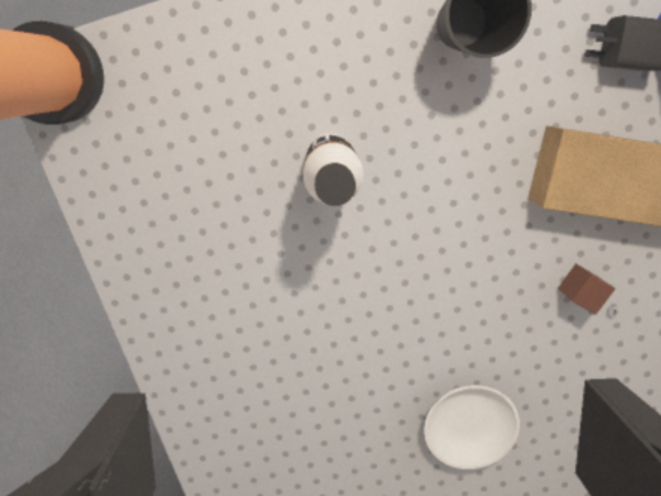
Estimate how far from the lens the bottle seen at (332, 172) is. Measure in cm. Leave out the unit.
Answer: 38.4
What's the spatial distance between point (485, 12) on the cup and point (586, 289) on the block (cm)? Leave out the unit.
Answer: 27.6
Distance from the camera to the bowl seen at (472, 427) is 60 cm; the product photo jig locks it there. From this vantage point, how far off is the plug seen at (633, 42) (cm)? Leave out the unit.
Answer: 45.4
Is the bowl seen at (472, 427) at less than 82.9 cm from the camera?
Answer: yes
